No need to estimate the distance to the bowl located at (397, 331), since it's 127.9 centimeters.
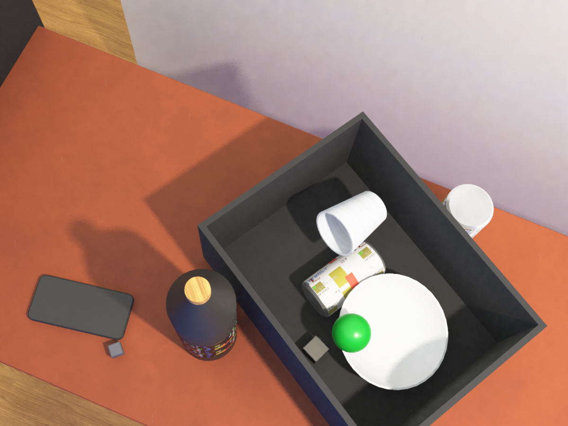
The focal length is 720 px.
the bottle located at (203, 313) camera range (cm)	97
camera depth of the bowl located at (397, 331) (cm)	127.9
